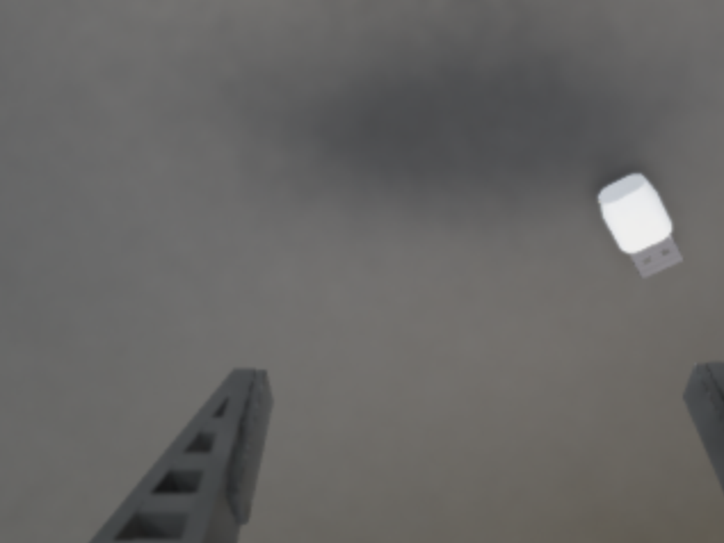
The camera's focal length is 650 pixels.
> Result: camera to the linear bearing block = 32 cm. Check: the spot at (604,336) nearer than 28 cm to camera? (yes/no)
yes
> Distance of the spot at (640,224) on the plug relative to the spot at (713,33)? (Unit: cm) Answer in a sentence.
As the crow flies, the spot at (640,224) on the plug to the spot at (713,33) is 5 cm.
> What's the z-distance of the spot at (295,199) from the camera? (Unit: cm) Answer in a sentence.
Measured from the camera, the spot at (295,199) is 18 cm away.
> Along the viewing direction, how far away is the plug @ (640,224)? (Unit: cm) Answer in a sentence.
The plug @ (640,224) has a depth from the camera of 17 cm.
